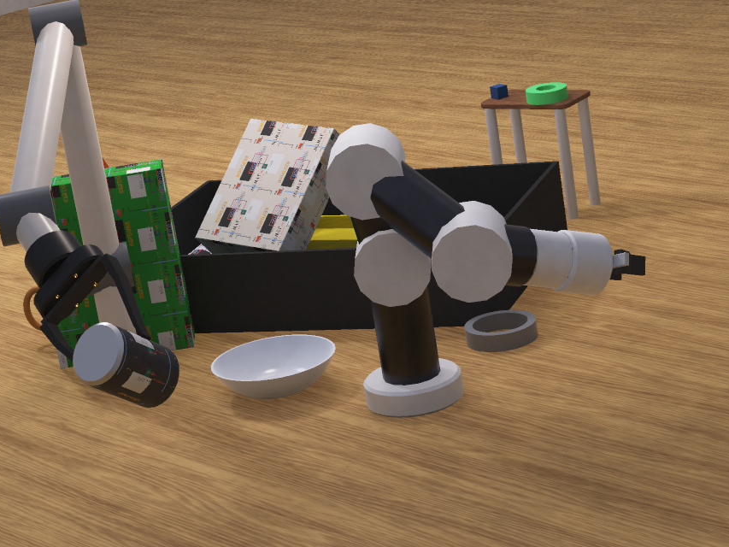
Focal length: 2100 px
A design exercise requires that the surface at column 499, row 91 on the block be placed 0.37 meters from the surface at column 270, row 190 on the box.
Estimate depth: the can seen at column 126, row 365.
2.34 meters
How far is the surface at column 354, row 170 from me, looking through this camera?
2.55 meters
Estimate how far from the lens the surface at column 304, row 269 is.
2.99 meters
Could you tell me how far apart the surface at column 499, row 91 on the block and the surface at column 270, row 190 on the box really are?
0.48 meters
